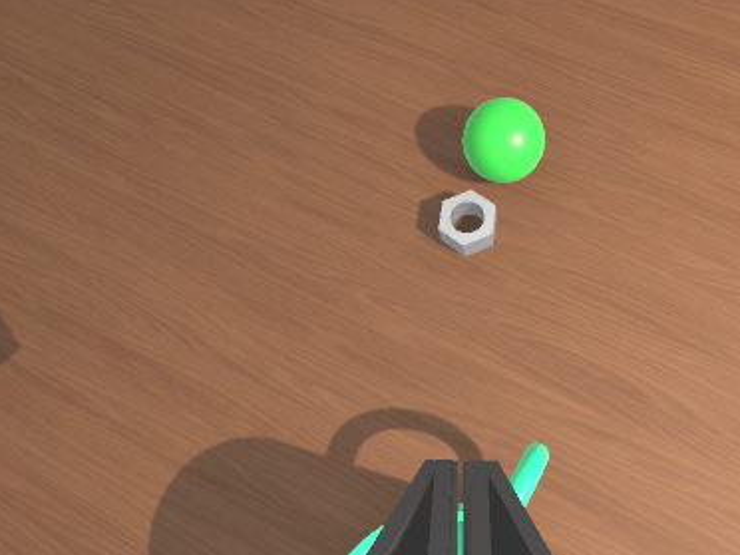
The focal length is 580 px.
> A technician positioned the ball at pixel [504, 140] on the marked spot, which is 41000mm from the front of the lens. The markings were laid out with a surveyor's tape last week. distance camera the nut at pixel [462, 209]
352mm.
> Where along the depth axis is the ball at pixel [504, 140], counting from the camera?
I think there's been a mix-up: it looks like 320mm, not 41000mm.
